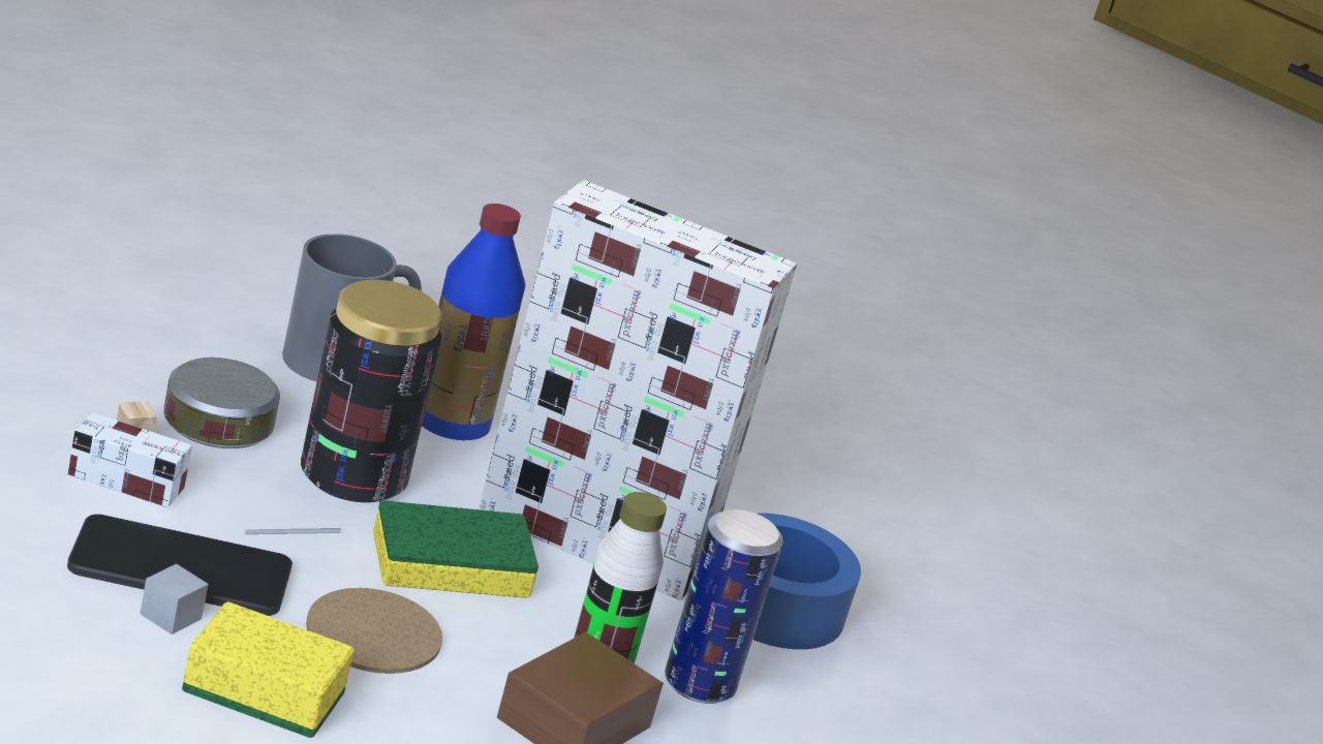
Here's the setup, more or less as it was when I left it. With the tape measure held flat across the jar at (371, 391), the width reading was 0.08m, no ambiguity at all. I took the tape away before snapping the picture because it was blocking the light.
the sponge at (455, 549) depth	1.81m.
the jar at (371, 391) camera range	1.83m.
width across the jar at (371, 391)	0.08m.
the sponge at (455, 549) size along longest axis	0.11m.
